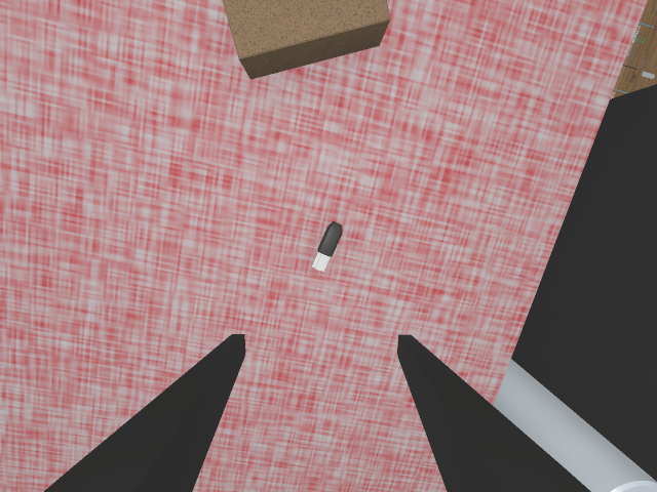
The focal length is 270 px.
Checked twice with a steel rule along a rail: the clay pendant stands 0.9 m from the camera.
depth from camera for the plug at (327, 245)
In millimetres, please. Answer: The depth of the plug at (327, 245) is 231 mm.
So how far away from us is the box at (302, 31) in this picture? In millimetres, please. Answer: Relative to the camera, the box at (302, 31) sits at a depth of 180 mm.
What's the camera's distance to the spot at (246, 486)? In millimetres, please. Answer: Measured from the camera, the spot at (246, 486) is 290 mm away.
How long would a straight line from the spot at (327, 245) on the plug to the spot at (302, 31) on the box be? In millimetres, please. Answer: The straight-line distance between the spot at (327, 245) on the plug and the spot at (302, 31) on the box is 153 mm.
